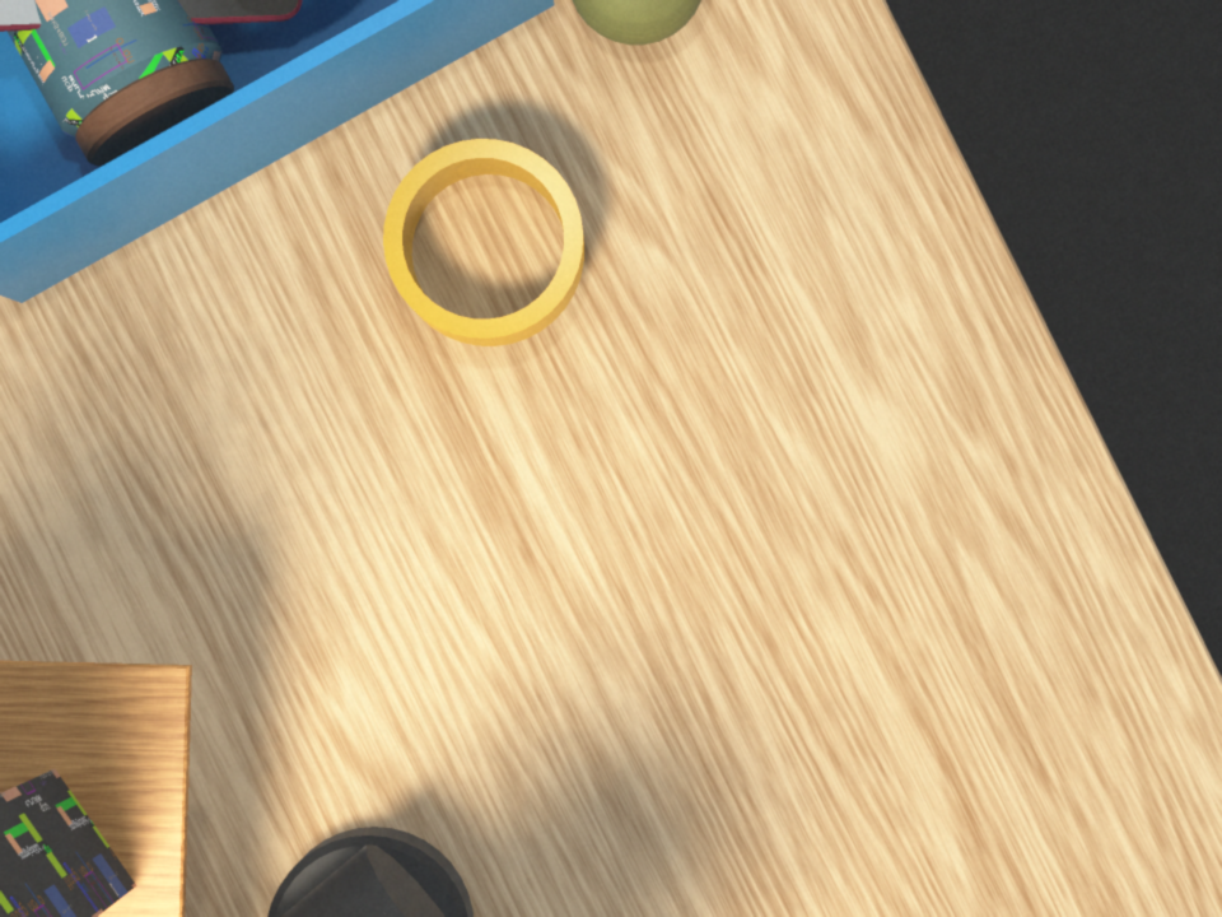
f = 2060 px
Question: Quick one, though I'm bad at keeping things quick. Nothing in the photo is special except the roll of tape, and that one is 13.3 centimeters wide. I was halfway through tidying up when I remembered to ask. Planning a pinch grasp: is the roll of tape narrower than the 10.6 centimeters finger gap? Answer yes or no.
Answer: No.

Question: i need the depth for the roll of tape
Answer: The camera is 135.3 centimeters from the roll of tape.

